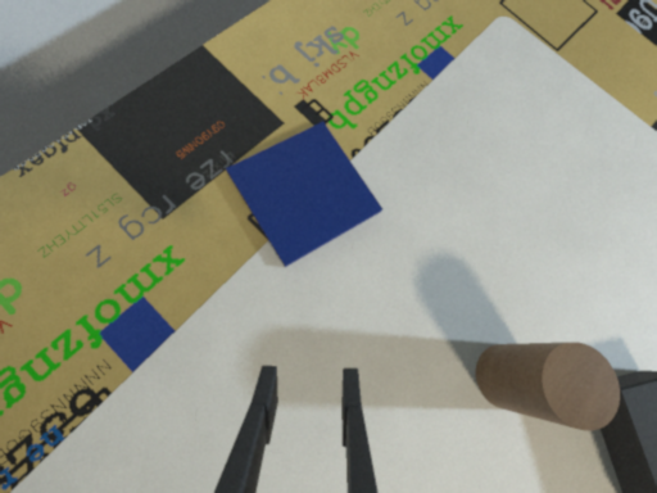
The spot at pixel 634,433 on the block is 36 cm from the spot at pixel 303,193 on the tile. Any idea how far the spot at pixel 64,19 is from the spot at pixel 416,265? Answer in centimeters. 57 cm
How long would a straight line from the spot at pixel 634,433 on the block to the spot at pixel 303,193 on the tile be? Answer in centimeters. 36 cm
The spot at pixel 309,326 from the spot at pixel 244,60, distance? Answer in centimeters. 30 cm
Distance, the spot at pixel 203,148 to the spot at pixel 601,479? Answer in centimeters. 49 cm
